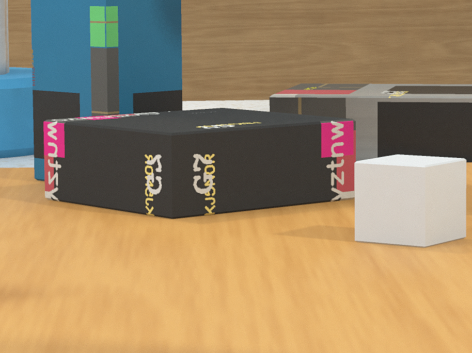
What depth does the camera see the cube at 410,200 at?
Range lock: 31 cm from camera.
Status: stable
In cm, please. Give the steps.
Distance from the camera = 31.0 cm (as stated)
No estimate is needed, so the answer is 31.0 cm.
